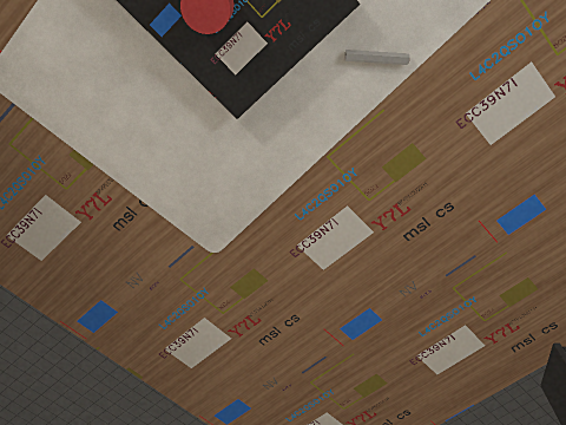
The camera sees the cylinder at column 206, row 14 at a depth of 34.6 cm.
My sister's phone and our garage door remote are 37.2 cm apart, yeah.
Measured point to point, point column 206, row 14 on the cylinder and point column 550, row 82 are 26.7 cm apart.
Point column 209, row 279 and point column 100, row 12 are 24.6 cm apart.
